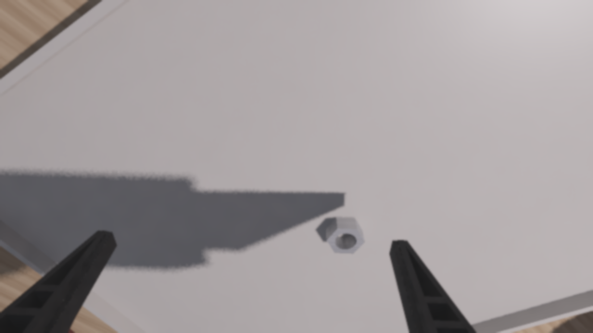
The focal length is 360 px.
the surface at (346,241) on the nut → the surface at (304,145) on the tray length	0.057 metres
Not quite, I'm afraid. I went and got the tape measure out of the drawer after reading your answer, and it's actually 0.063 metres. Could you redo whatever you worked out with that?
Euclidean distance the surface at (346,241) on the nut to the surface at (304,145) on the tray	0.063 metres
